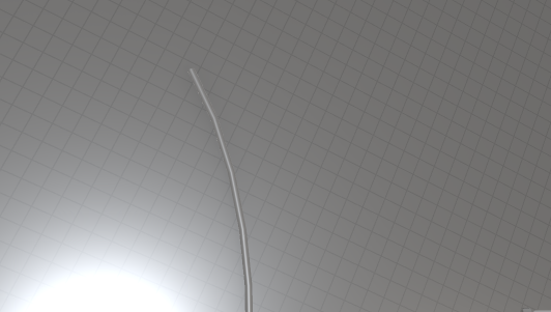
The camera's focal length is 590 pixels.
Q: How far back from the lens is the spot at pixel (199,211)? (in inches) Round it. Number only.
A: 15
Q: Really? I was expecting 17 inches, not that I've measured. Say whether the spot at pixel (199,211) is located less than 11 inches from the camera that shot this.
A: No
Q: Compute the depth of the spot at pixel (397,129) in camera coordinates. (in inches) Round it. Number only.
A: 17
